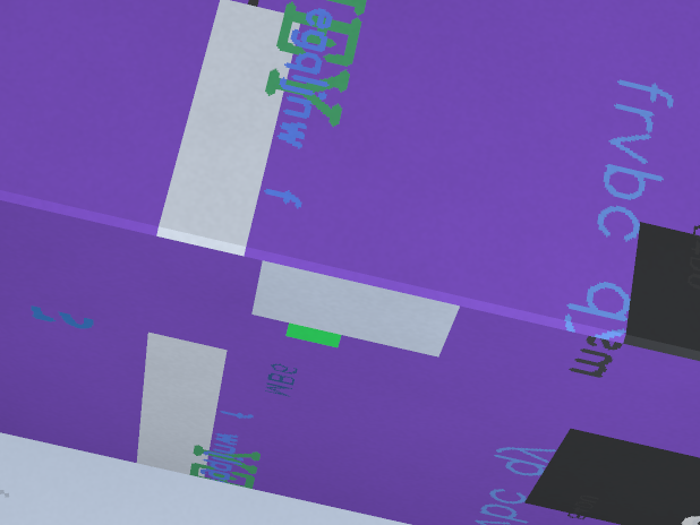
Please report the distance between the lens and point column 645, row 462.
231 mm
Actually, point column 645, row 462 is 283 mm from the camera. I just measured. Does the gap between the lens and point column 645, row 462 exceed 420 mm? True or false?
false
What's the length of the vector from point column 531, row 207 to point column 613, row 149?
17 mm
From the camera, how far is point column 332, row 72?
265 mm
